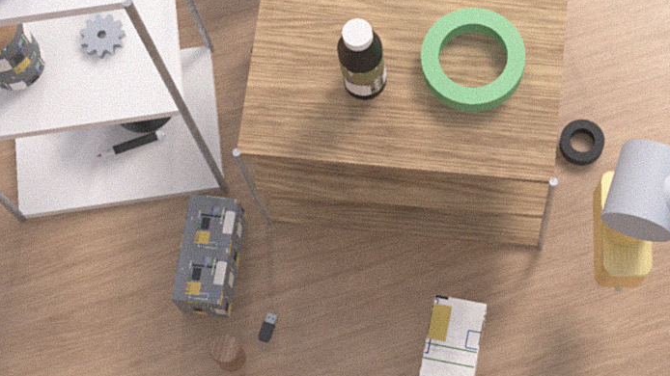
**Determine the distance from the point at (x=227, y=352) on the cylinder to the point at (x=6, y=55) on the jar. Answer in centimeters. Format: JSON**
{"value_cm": 45}

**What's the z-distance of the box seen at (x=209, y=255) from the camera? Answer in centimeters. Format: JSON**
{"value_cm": 170}

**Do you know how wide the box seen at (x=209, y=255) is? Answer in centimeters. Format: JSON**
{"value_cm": 7}

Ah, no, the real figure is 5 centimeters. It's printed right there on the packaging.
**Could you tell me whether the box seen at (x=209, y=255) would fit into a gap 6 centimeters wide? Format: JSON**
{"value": true}

